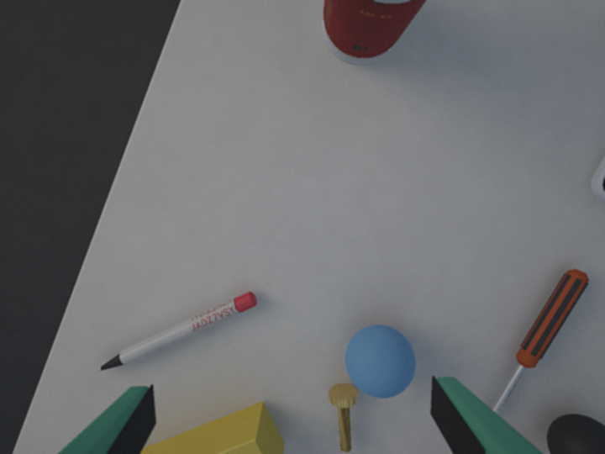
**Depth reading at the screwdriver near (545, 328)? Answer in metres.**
0.231 metres

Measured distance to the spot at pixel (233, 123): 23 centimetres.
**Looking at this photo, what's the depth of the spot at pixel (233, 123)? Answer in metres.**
0.23 metres

